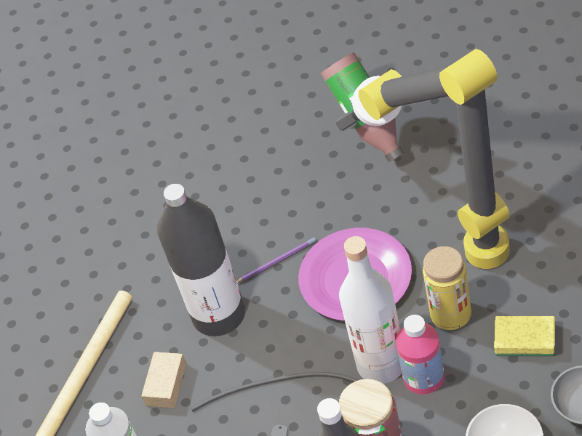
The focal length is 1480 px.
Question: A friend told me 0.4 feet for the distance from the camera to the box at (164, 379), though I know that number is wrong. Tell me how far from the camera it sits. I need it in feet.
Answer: 7.4

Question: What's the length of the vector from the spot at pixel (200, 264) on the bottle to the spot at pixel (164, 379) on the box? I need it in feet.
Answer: 0.7

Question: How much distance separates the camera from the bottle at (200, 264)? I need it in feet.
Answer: 7.2

